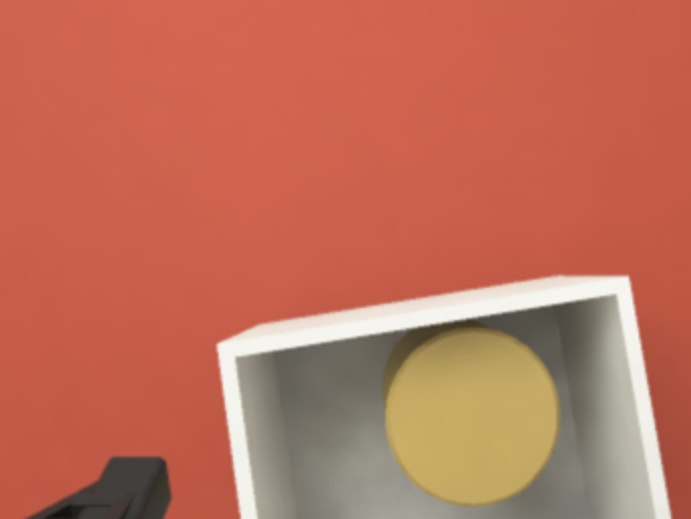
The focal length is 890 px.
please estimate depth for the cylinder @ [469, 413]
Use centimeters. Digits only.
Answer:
22.3
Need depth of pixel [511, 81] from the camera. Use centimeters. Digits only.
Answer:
29
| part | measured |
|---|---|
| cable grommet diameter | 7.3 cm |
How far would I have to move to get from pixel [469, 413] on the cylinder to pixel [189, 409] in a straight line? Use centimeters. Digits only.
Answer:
10.5
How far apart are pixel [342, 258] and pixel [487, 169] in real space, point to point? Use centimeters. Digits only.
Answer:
5.6
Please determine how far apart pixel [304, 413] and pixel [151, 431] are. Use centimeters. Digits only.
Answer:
4.8
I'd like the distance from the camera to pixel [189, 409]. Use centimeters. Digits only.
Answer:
29.1
